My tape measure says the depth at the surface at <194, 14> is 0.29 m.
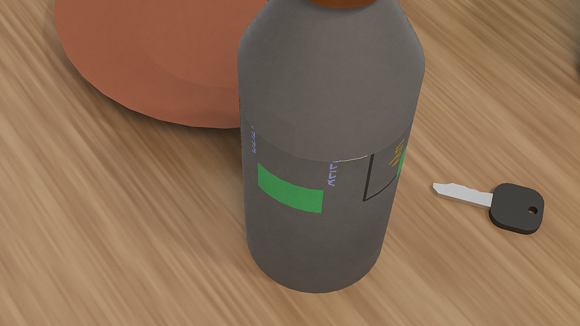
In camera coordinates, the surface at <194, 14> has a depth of 0.29 m.
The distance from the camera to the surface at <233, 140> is 0.261 m.
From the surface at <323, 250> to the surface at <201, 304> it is 0.043 m.
